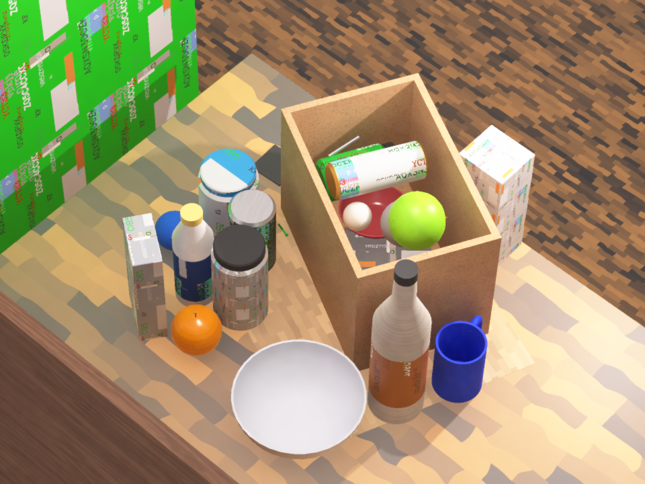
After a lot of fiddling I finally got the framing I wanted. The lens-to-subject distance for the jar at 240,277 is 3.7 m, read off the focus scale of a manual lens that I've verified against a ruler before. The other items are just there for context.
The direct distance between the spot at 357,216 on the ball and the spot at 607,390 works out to 0.5 m.
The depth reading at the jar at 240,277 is 3.7 m.
